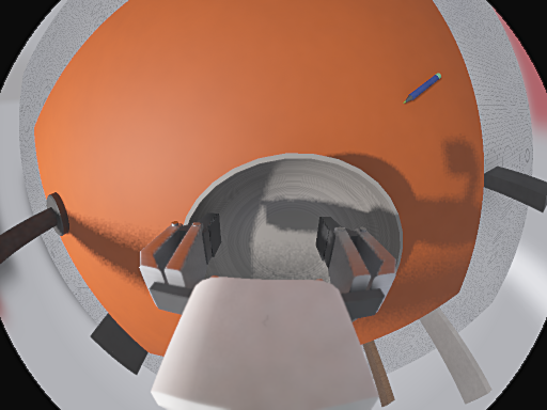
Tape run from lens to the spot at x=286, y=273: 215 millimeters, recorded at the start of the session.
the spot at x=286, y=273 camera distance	215 millimeters
